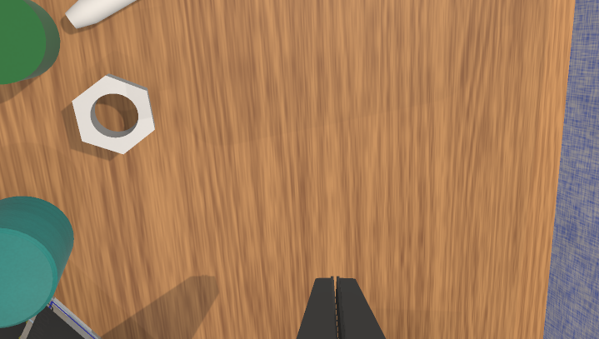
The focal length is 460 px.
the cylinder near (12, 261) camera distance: 0.15 meters
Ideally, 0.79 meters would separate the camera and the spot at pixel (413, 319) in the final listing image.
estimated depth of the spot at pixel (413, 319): 0.25 meters
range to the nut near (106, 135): 0.17 meters
